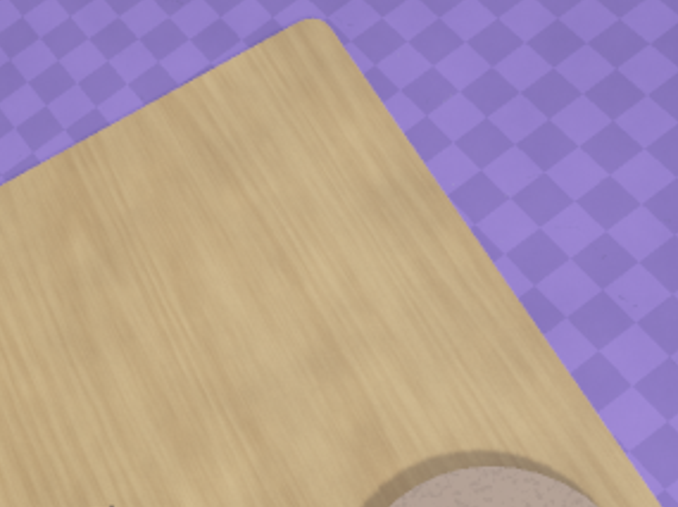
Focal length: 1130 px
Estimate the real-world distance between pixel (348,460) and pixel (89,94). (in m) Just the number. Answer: 0.183
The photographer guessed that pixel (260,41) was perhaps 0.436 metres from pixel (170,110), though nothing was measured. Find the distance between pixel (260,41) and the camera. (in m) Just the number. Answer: 0.441
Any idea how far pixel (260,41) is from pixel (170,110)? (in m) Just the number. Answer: 0.044
